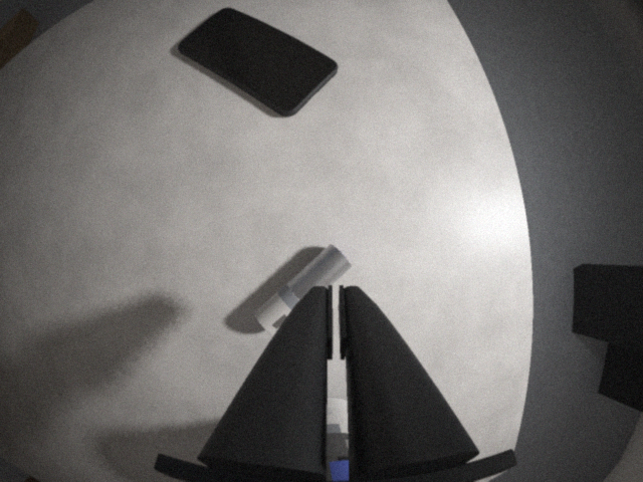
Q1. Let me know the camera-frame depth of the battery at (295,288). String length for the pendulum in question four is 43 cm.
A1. 16.9 cm.

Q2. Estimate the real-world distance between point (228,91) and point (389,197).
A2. 15.4 cm.

